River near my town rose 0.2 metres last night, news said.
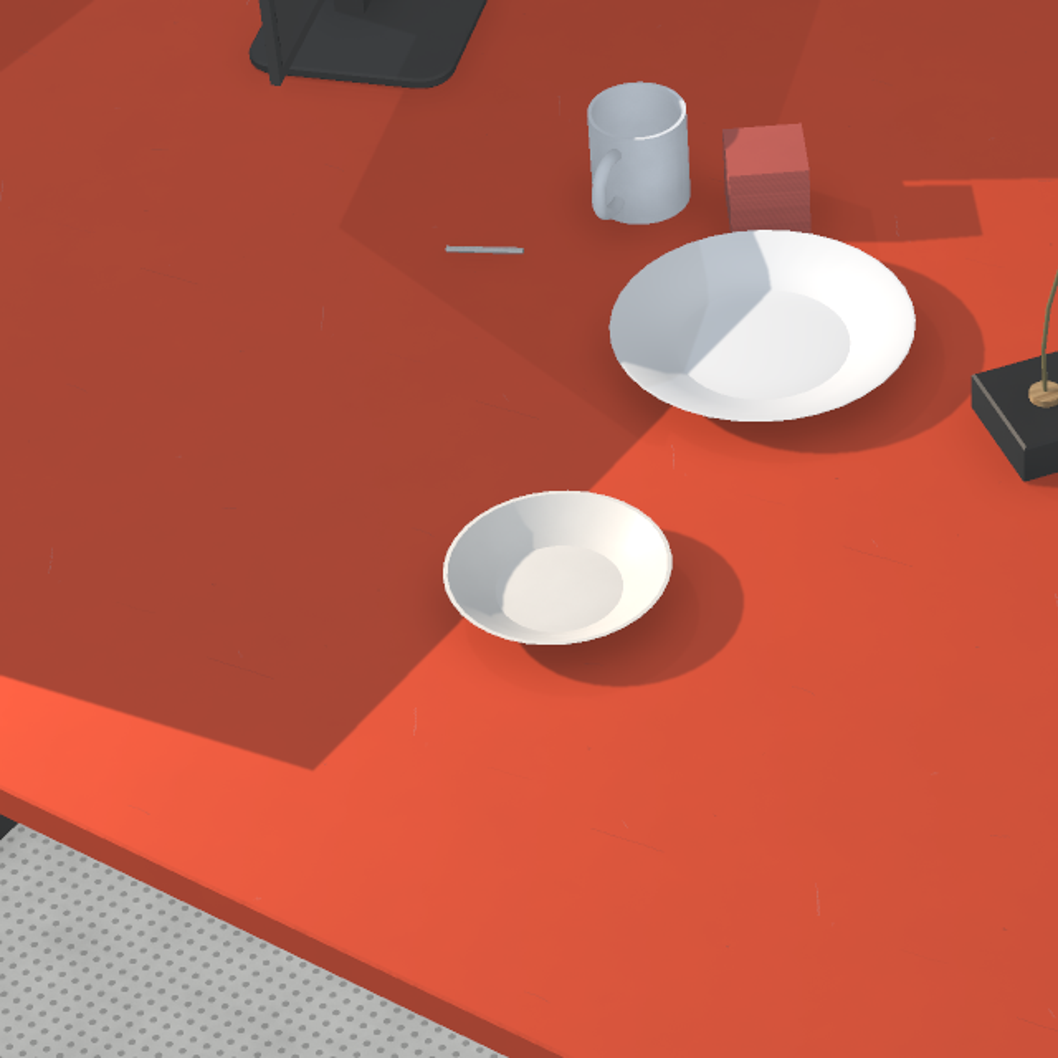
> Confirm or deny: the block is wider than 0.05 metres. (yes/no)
yes
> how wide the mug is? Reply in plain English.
About 0.07 metres.
